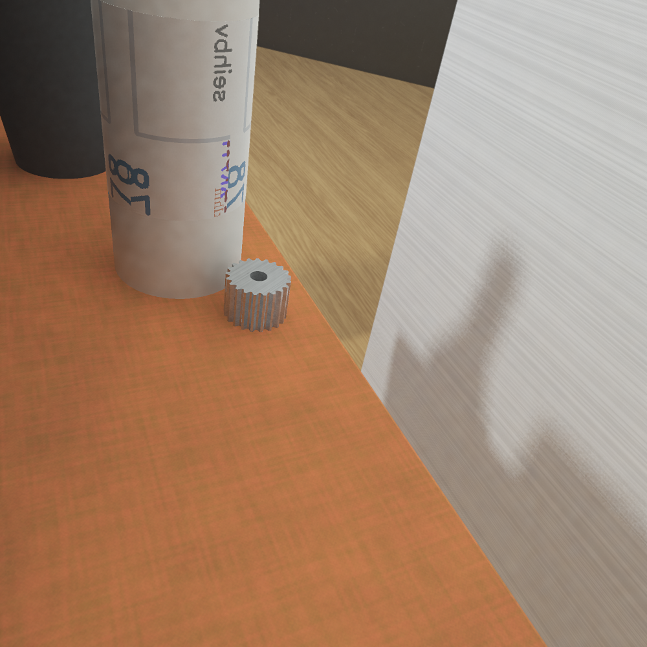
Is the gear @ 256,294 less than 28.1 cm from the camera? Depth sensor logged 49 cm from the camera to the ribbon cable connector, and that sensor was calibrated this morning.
Yes.
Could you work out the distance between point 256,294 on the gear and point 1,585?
Close to 13.1 cm.
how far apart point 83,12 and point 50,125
About 6.1 cm.
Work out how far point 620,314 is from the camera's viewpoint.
It's 51.6 cm away.
